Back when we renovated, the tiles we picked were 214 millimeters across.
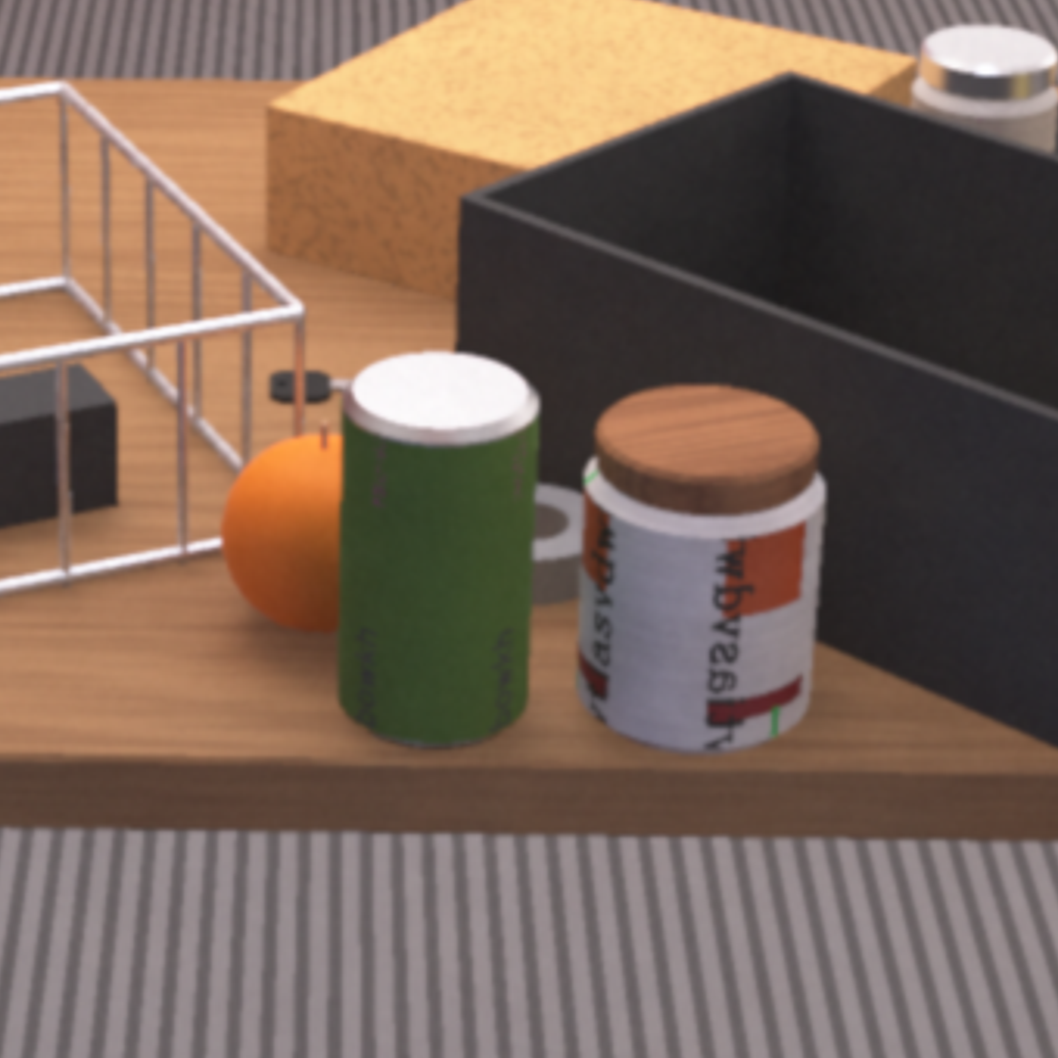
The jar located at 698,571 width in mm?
78 millimeters.

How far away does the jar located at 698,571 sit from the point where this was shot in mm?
1190 millimeters.

